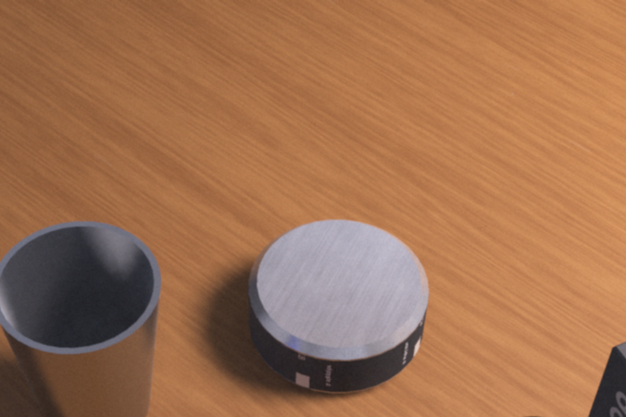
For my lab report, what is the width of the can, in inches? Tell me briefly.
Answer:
For the can, the width is 3.3 inches.
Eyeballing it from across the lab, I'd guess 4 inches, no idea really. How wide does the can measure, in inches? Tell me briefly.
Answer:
Edge to edge, the can spans 3.3 inches.
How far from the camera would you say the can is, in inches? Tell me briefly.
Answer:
Relative to the camera, the can sits at a depth of 24.3 inches.
